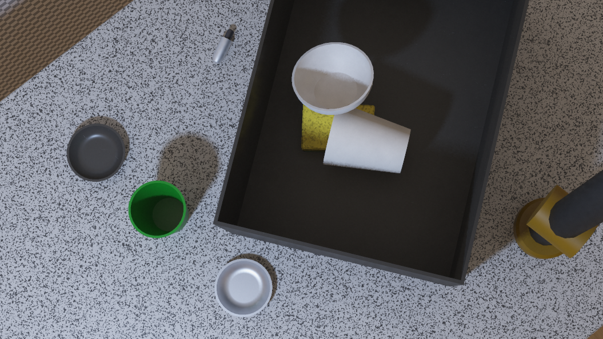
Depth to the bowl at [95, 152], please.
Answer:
1.69 metres
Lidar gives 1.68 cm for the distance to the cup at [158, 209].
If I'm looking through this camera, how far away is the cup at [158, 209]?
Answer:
About 1.68 metres, going by the photo. Is 1.68 cm a typo?
